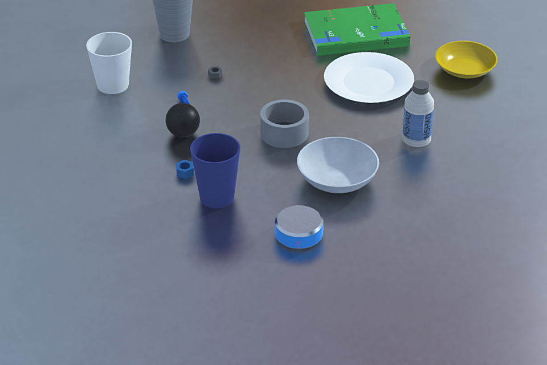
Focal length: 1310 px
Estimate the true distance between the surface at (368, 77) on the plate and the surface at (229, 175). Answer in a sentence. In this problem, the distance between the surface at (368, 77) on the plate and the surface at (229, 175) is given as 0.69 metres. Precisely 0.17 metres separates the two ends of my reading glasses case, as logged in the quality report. The straight-line distance between the surface at (368, 77) on the plate and the surface at (229, 175) is 0.69 metres.
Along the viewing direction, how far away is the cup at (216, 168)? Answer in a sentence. The z-distance from the camera to the cup at (216, 168) is 3.16 metres.
